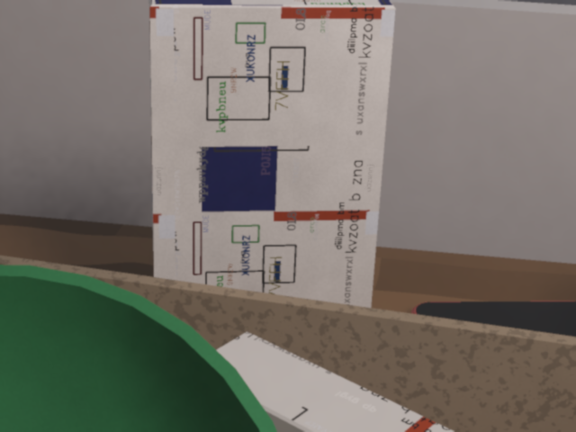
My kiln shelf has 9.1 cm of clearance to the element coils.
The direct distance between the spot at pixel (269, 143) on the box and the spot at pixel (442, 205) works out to 31.5 cm.
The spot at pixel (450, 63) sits 66.4 cm from the camera.
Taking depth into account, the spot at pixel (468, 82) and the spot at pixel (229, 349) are 35.8 cm apart.
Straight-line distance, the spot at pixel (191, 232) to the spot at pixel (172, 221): 0.8 cm.
